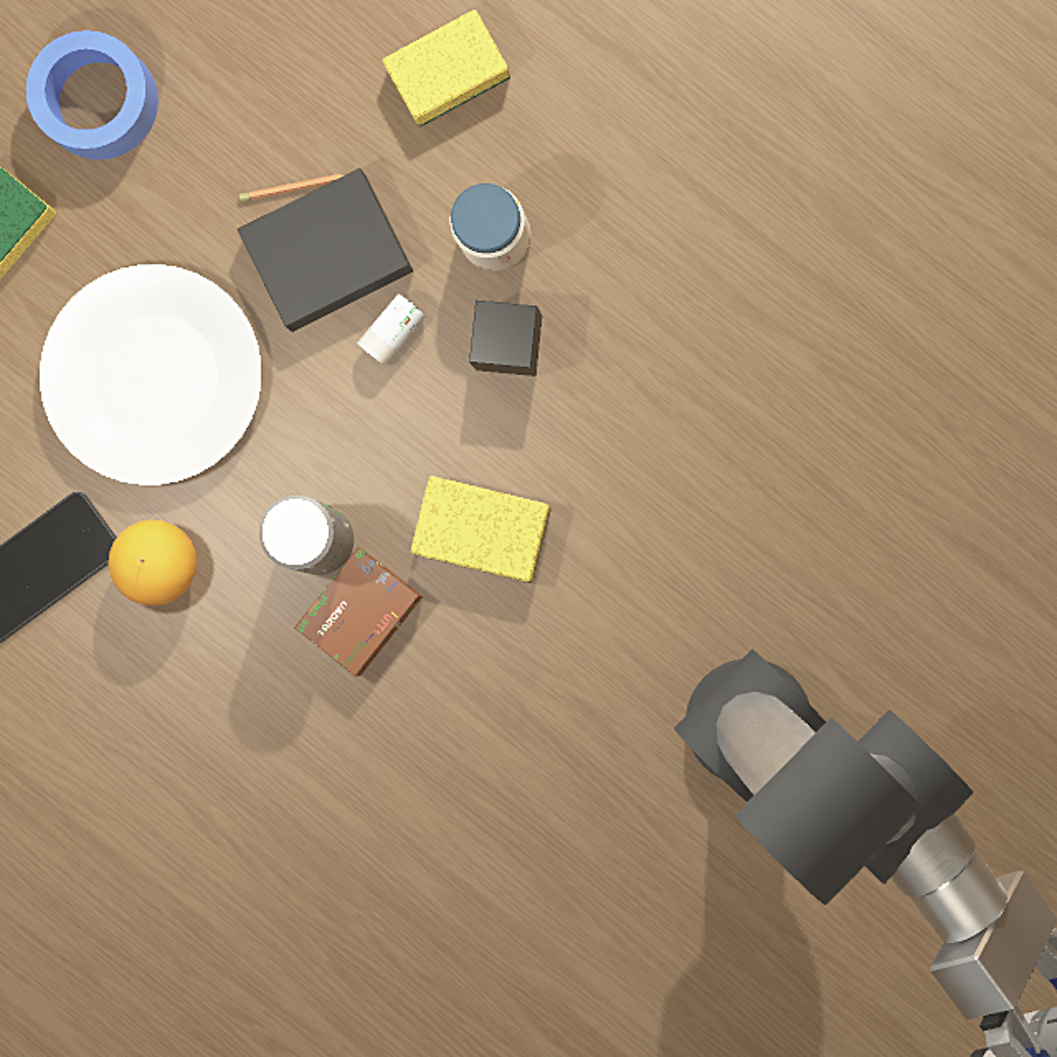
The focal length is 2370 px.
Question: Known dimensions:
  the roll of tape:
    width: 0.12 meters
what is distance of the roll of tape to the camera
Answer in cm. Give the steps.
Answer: Actual size ≈ 12.0 cm (your figure)
Opposite edges: (44, 48), (138, 142)
Size in pixels = √((138 − 44)² + (142 − 48)²) = 133 px
Depth = focal length × actual size ÷ size in pixels = 2370 × 12.0 ÷ 133 = 213.8 cm
